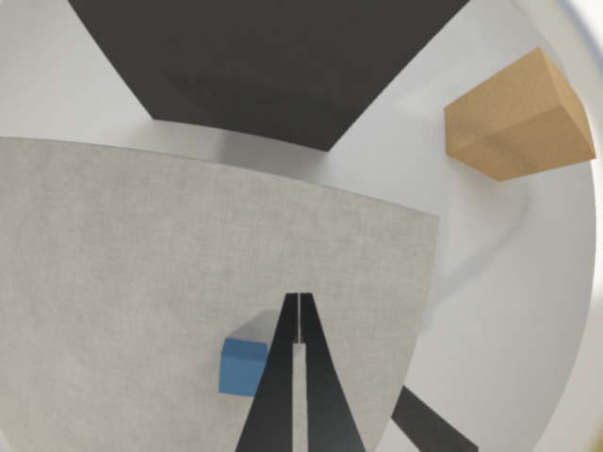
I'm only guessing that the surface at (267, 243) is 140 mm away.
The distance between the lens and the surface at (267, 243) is 224 mm.
